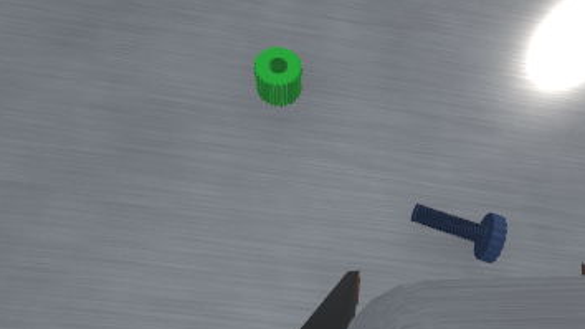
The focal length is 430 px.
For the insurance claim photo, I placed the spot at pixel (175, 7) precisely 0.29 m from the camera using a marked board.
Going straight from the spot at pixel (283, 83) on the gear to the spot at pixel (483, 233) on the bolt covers 0.14 m.
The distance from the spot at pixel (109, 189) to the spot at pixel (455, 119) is 0.2 m.
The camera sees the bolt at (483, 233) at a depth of 0.21 m.
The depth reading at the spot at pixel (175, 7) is 0.29 m.
